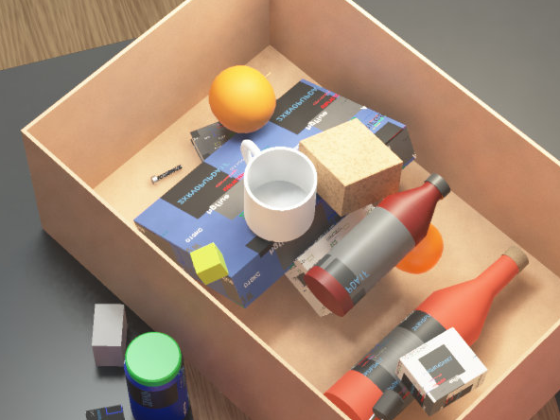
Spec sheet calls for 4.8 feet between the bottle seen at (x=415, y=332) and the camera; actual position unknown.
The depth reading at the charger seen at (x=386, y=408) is 7 feet.
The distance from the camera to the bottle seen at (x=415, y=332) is 7.2 feet.
